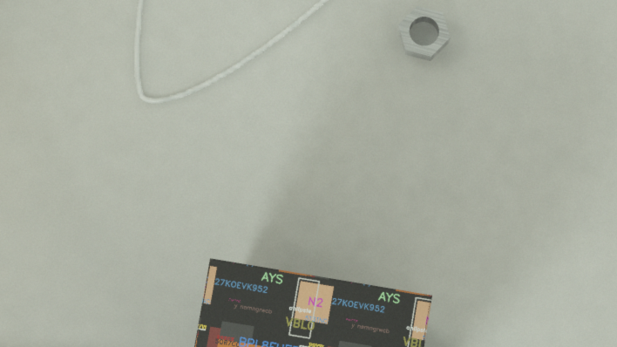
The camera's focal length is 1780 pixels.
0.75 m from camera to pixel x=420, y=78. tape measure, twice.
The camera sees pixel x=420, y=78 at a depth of 0.75 m.
